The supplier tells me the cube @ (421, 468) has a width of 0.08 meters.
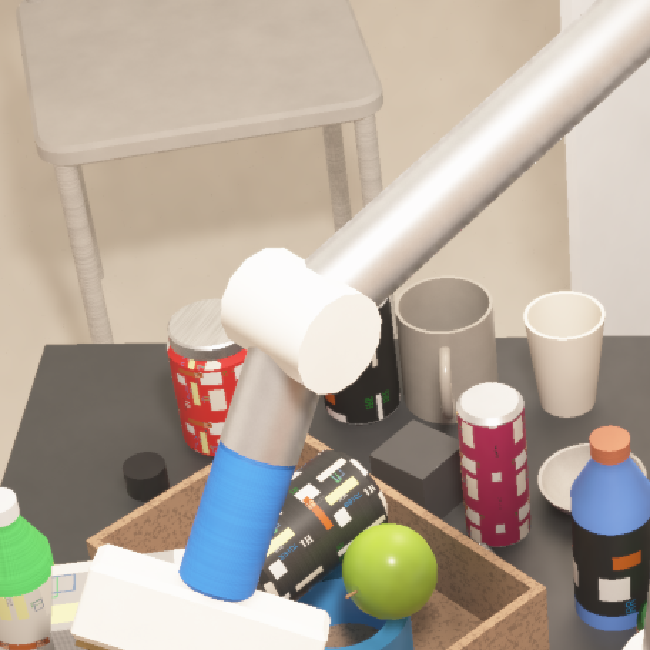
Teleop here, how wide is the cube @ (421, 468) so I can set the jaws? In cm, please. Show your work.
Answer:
Physical size = 8.0 cm (given)
Answer: 8.0 cm
